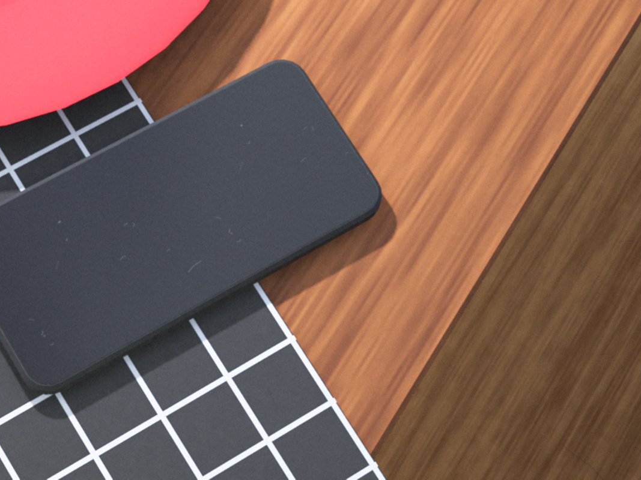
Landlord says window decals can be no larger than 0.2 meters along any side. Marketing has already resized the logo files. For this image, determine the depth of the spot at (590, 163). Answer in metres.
1.33 meters
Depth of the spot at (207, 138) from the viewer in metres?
0.62 meters
